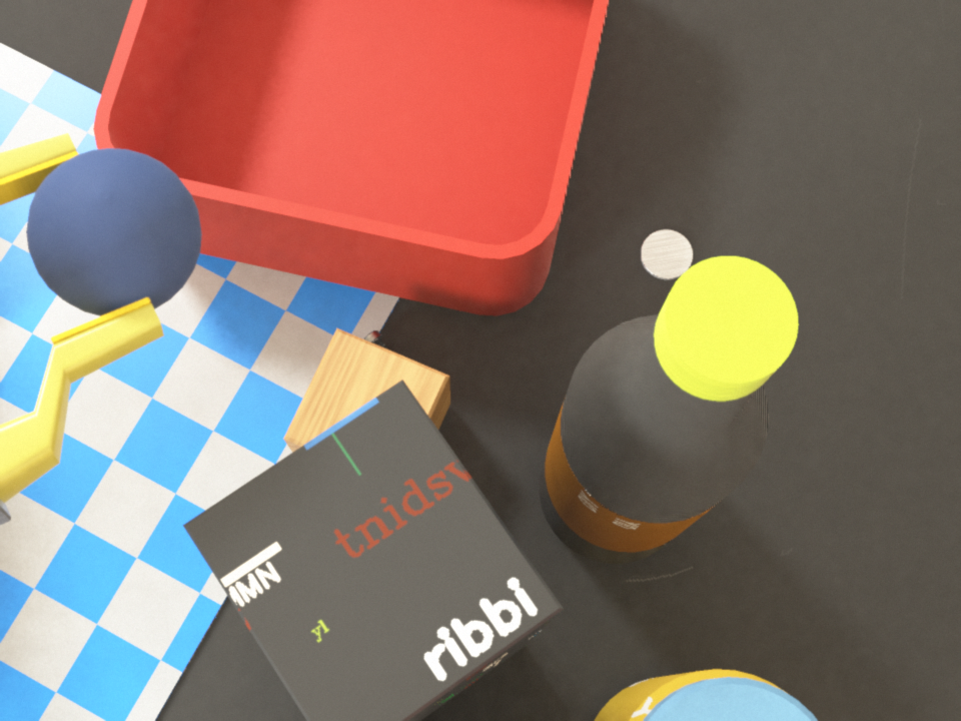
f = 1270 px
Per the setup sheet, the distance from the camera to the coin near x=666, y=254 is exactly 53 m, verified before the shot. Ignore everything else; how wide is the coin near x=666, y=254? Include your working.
53 m can't be right, so I'll go by the picture.
Depth ~ 53.4 cm
Edge pixels: (641, 254), (692, 254)
Size in the image = 692 - 641 = 51 px
Physical size = depth * size in the image / focal length = 53.4 * 51 / 1270 = 2.1 cm
